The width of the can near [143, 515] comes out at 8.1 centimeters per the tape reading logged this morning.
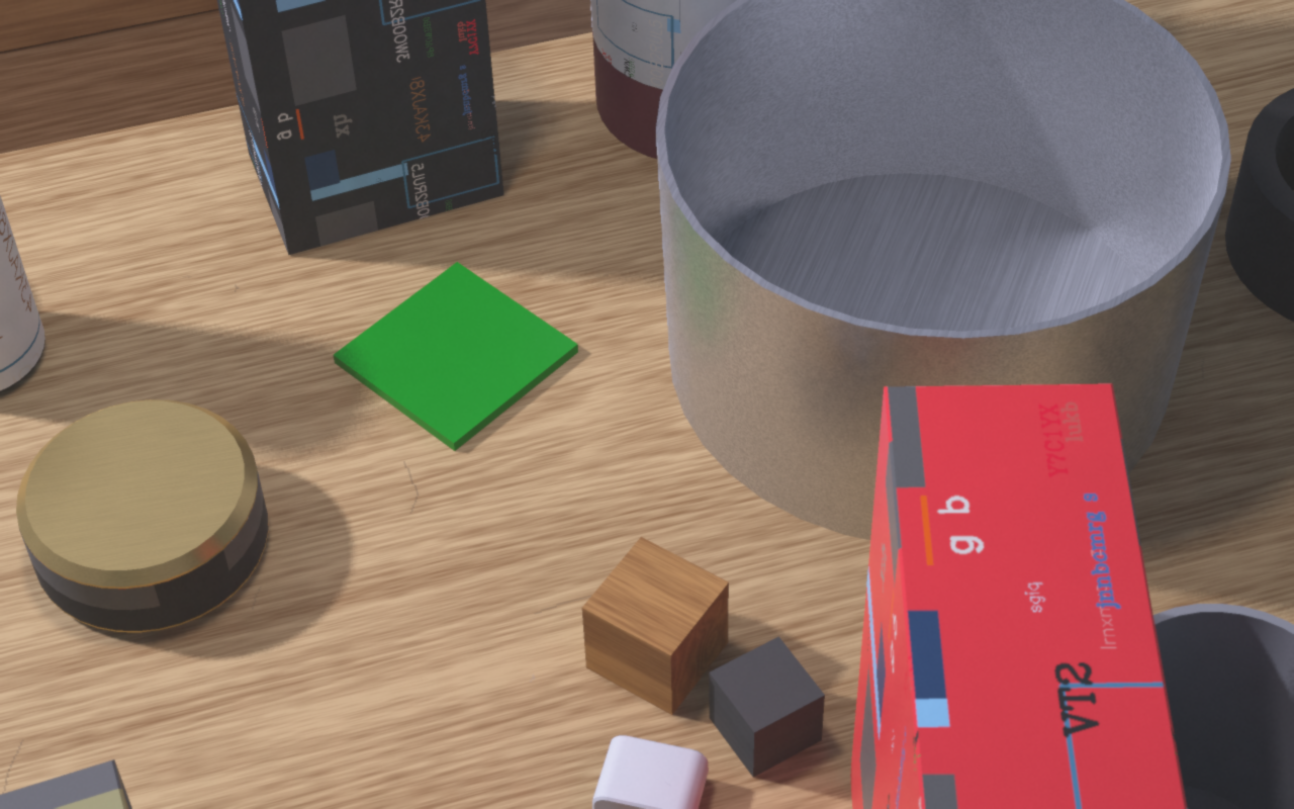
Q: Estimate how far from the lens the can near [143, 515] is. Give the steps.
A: True size = 8.1 cm (your figure)
Edges: (25, 545), (261, 486)
Apparent size = sqrt((261 - 25)^2 + (545 - 486)^2) = 243 px
Focal length: about 2300 px
Distance = focal length * true size / apparent size = 2300 * 8.1 / 243 = 76.7 cm
